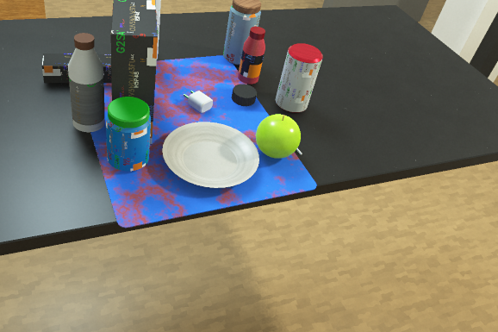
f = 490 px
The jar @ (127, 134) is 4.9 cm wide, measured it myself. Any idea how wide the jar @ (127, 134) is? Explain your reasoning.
Physical span ≈ 4.9 cm, as given
No estimate is needed, so the answer is 4.9 cm.
